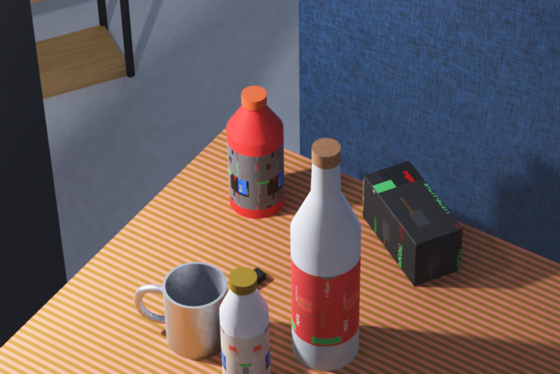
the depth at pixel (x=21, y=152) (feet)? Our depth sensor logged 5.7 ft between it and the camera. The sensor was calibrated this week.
5.7 ft.
